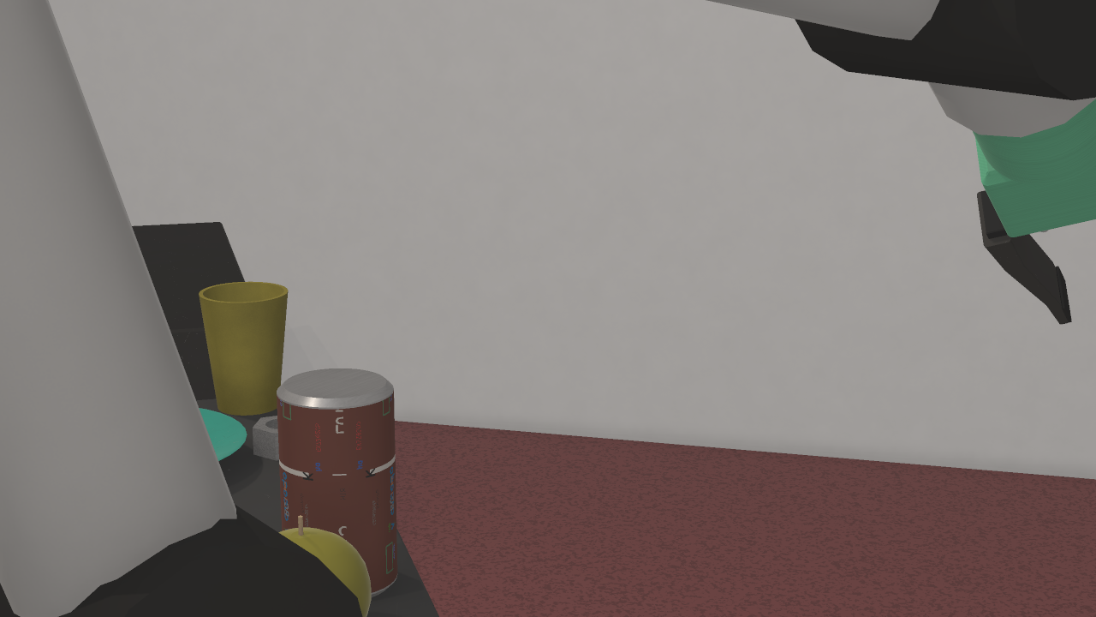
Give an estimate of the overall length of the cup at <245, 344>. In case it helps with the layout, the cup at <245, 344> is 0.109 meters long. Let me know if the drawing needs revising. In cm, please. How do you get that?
True size ~ 10.9 cm (as stated)
Answer: 10.9 cm
